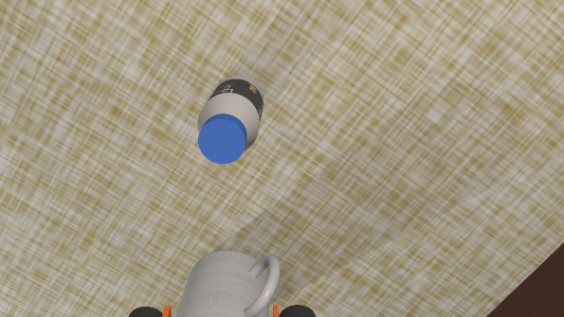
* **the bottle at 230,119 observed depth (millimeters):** 294
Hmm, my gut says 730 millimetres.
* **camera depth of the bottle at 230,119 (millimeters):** 294
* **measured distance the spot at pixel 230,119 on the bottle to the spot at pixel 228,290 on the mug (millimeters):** 169
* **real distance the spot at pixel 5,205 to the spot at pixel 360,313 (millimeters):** 359
